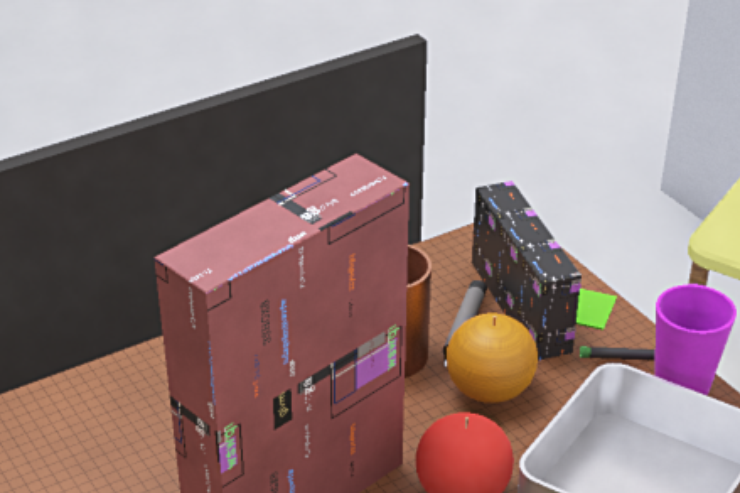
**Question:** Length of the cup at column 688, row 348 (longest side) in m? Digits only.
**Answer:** 0.09

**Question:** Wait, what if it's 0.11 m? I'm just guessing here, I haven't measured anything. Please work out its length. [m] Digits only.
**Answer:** 0.09

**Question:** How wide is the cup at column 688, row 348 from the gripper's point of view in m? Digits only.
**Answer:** 0.062

